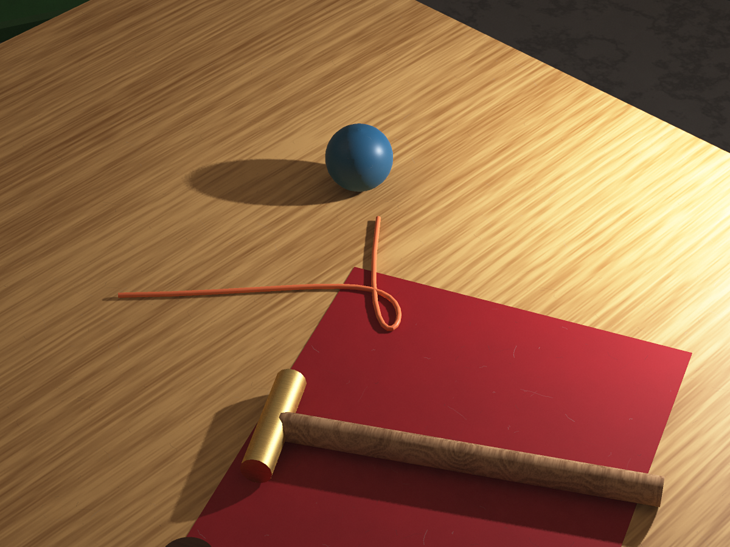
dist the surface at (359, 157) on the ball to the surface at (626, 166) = 0.3 m.
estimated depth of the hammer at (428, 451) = 1.4 m.
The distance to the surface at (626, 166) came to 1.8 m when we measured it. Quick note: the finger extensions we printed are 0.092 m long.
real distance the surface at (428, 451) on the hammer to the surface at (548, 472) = 0.1 m.
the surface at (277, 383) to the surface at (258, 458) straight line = 0.1 m.
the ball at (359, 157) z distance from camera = 1.7 m.
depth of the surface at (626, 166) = 1.8 m.
